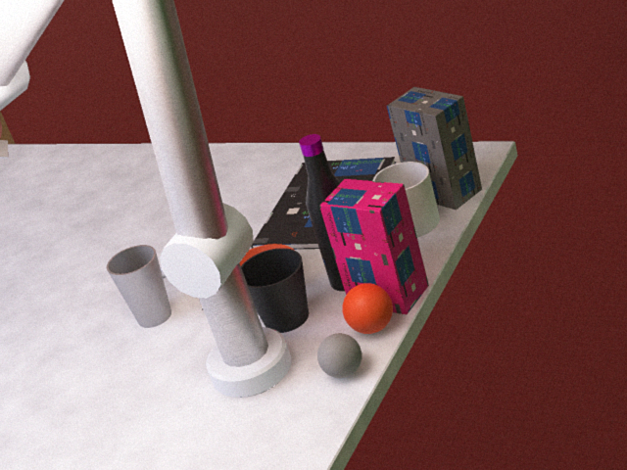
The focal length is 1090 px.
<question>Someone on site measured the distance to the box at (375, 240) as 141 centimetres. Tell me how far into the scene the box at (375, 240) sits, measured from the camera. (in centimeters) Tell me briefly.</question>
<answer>141 centimetres.</answer>
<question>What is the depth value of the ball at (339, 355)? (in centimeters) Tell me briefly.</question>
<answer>135 centimetres.</answer>
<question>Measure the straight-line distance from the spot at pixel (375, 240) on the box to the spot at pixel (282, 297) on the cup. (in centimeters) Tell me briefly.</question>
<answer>15 centimetres</answer>
